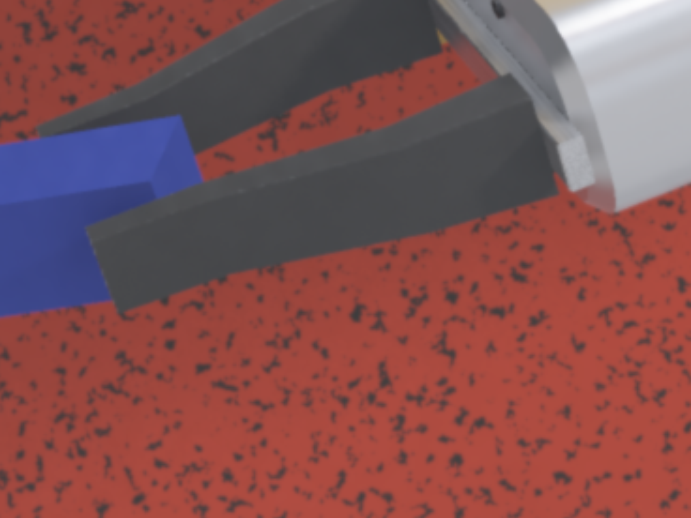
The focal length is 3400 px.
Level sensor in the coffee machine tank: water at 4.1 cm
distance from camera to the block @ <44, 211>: 75.1 cm
